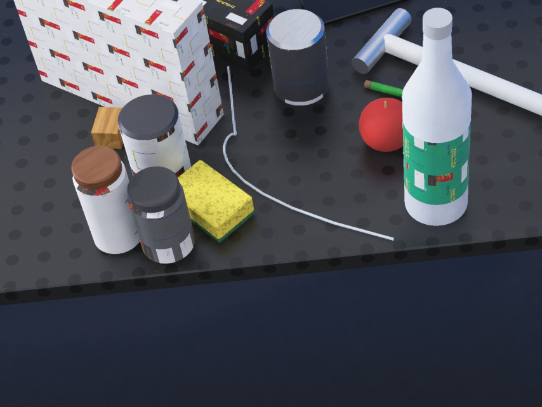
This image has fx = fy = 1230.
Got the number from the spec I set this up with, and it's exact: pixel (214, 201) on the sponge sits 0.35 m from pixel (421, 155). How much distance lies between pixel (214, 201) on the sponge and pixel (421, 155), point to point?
0.35 m.
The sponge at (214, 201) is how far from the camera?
1.95 m.
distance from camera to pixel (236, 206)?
1.94 m.
